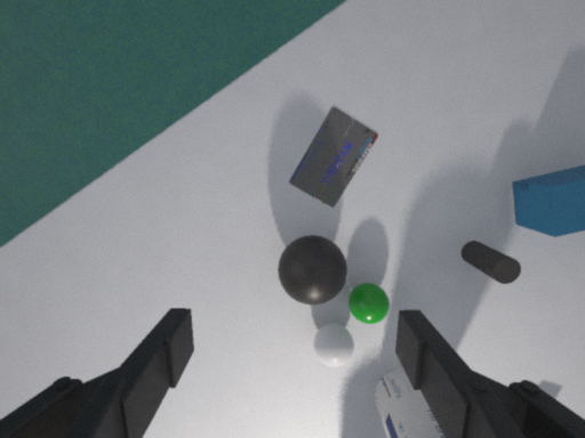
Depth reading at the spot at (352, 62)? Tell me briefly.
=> Roughly 0.287 m.
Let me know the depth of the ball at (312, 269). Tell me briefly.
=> I'd estimate 0.262 m.
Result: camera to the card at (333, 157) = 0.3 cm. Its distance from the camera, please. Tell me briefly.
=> About 0.305 m, going by the photo. Is 0.3 cm a typo?
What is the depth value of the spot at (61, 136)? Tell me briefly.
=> Maybe 1.065 m.
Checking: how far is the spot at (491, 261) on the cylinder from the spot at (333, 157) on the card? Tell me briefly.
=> Approximately 0.175 m.
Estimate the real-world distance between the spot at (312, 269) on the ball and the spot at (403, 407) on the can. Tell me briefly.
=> About 0.177 m, straight-line.
